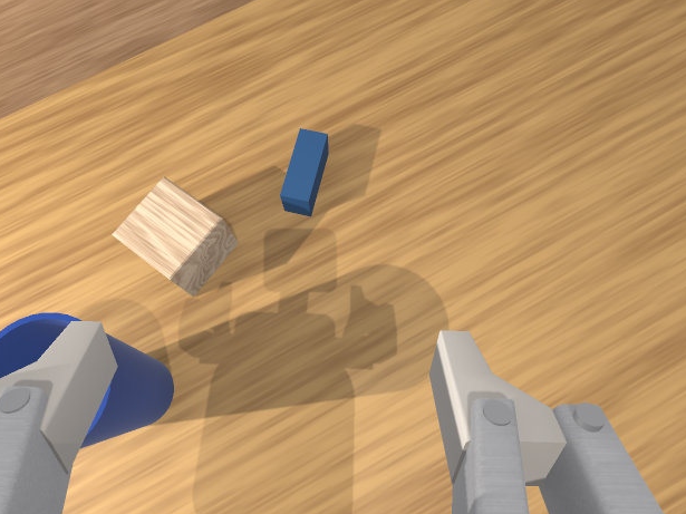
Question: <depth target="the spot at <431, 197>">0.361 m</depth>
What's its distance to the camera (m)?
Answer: 0.361 m

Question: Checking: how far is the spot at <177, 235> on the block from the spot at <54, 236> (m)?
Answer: 0.125 m

